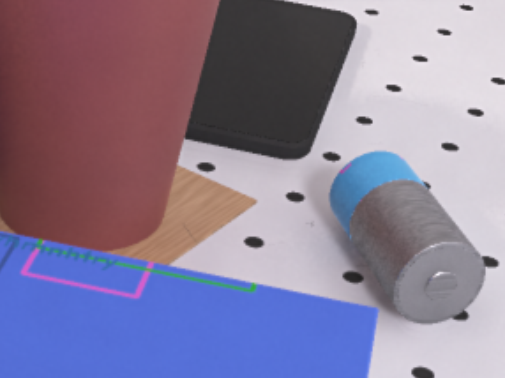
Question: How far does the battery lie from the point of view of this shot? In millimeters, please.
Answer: 456

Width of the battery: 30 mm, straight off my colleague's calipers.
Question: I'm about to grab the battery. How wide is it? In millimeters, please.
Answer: 30

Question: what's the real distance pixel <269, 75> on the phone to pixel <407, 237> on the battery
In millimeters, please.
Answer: 155

